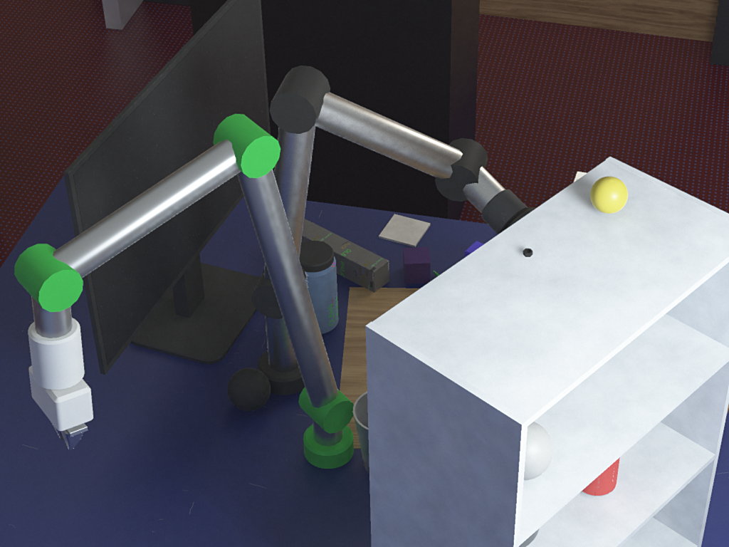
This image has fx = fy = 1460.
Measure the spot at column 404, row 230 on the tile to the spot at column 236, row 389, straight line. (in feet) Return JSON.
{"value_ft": 1.7}

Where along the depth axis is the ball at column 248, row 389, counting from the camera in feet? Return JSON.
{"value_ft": 7.1}

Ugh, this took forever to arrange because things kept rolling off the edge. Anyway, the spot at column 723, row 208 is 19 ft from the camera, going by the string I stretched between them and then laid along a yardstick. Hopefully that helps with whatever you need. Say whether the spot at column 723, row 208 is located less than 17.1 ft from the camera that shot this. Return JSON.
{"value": false}

